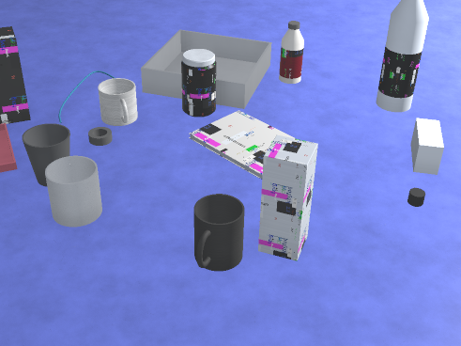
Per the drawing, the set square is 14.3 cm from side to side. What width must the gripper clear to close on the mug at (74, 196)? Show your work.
Distance from the camera ≈ 112.3 cm
Edge pixels: (49, 194), (99, 187)
Size in pixels = sqrt((99 - 49)^2 + (194 - 187)^2) = 50 px
Focal length ≈ 620 px
Physical size = distance from the camera * size in pixels / focal length = 112.3 * 50 / 620 = 9.1 cm
